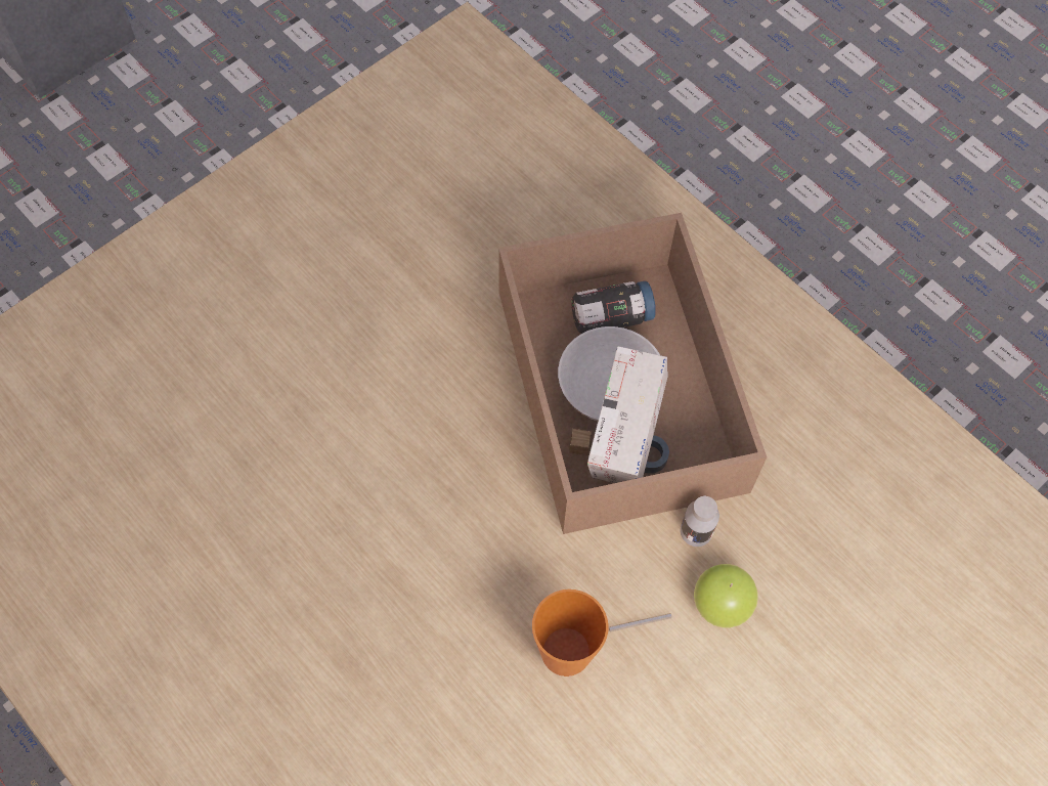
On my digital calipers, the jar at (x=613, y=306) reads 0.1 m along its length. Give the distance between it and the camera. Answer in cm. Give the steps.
Physical size: about 10.0 cm (given)
Edge pixels: (573, 315), (653, 299)
Size in the image = sqrt((653 - 573)^2 + (315 - 299)^2) = 82 px
Focal length: about 1280 px
Distance from the camera = focal length * physical size / size in the image = 1280 * 10.0 / 82 = 156.1 cm
